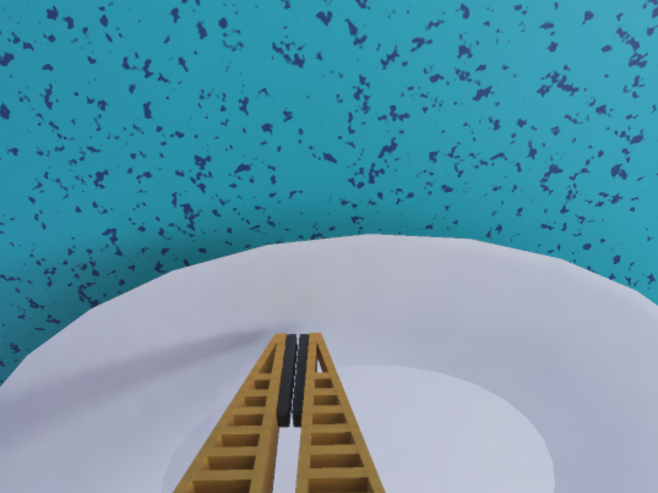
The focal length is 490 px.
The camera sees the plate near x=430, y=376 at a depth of 5 inches.
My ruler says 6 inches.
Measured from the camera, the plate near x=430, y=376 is 6 inches away.
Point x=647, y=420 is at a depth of 6 inches.
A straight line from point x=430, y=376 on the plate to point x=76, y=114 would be 5 inches long.
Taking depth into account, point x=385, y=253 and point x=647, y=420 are 4 inches apart.
